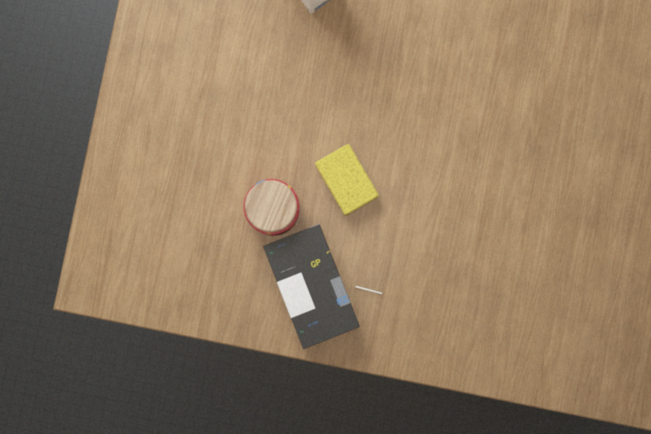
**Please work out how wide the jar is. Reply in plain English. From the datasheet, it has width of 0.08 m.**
Based on your figure, 0.08 m.

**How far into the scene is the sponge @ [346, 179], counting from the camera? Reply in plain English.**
The depth is 2.69 m.

